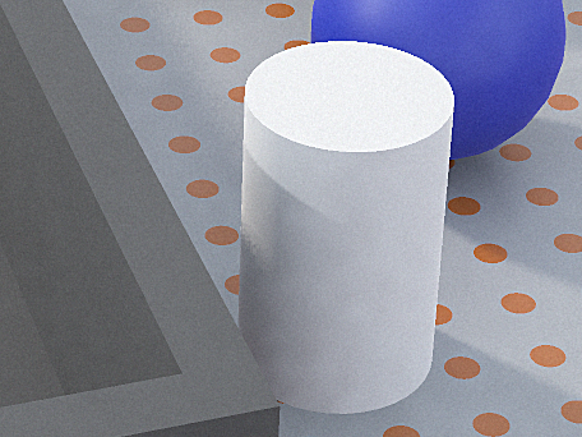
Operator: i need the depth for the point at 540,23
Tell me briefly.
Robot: The point at 540,23 sits about 24 inches away.
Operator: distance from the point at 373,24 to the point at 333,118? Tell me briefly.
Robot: The distance is about 3.3 inches.
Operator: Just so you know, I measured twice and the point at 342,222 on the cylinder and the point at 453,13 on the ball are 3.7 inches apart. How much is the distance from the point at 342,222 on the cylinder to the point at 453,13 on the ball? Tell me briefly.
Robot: It comes to 3.7 inches.
